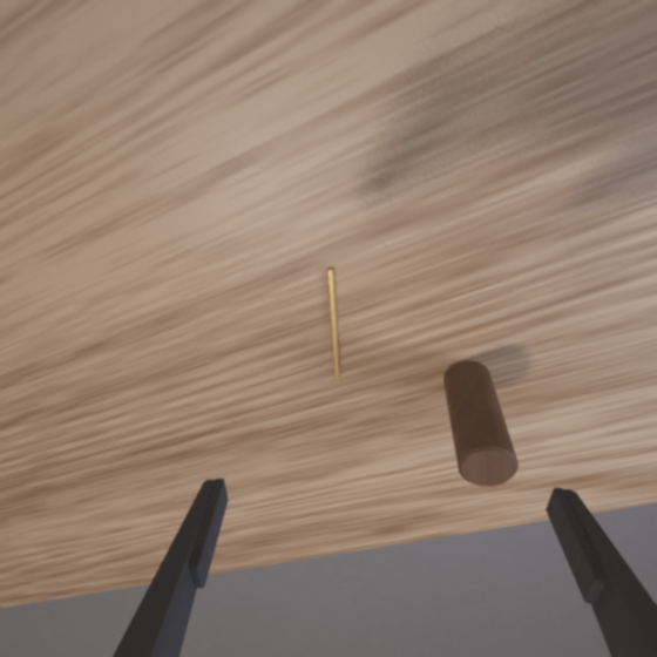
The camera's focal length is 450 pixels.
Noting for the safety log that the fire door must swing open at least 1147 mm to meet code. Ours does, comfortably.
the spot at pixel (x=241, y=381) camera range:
283 mm.
